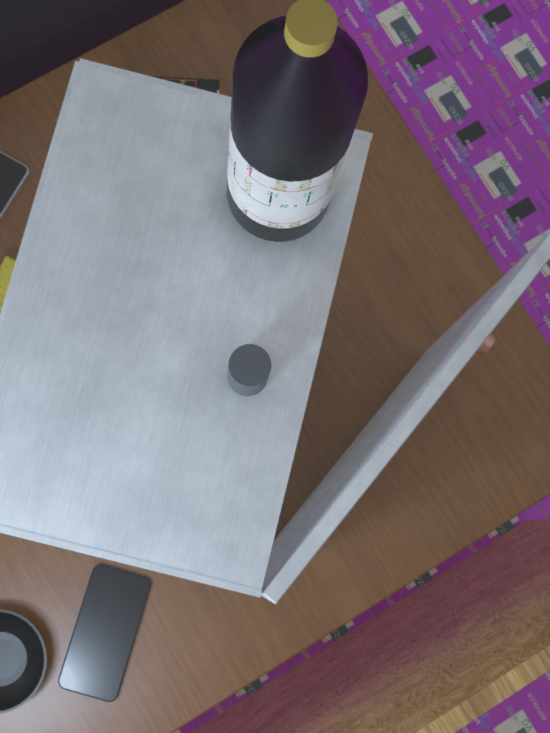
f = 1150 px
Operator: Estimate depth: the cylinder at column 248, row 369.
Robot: 89 centimetres
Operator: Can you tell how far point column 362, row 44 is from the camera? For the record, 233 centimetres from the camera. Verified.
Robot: 233 centimetres
